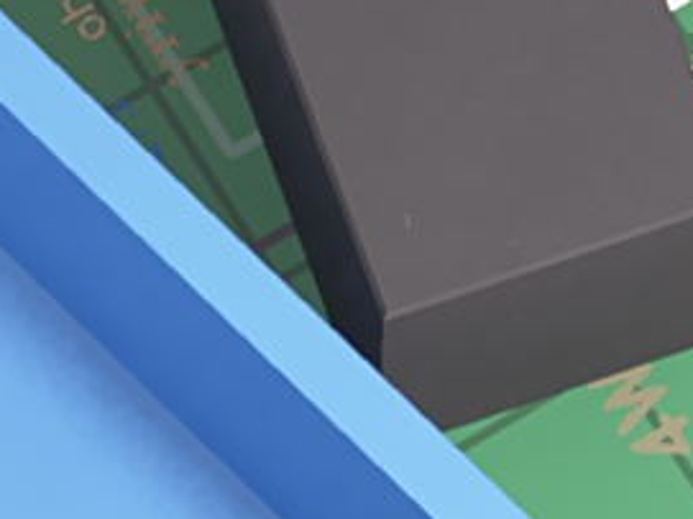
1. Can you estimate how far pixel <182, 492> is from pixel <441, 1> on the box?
8.8cm
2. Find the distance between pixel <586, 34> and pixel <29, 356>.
10.2cm
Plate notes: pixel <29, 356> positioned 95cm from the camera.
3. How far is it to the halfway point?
47.5cm
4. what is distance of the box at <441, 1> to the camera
90.1cm
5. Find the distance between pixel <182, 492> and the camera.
94.4cm
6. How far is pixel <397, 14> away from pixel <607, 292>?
4.9cm
